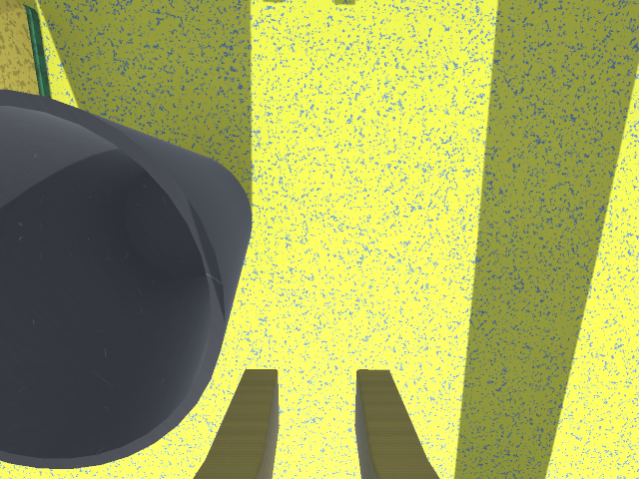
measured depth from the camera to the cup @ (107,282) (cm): 16
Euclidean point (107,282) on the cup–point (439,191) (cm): 14.8
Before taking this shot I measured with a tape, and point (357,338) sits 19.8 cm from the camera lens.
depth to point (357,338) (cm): 19.8
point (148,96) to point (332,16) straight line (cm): 8.7
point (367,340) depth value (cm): 19.8
